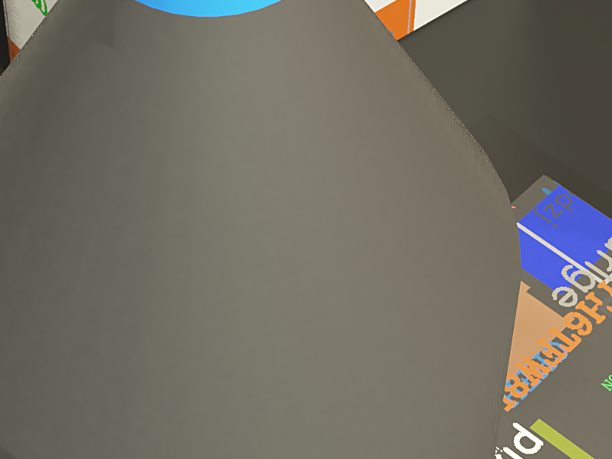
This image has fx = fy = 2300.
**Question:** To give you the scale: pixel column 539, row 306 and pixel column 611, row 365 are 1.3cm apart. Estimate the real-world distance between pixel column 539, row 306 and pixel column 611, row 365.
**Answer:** It's 1.3cm, as stated.

